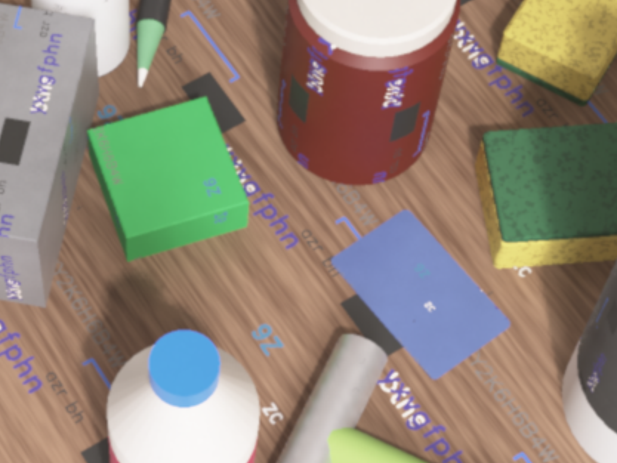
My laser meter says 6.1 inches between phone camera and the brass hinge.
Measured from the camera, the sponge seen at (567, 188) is 38.5 inches away.
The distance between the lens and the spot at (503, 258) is 38.6 inches.
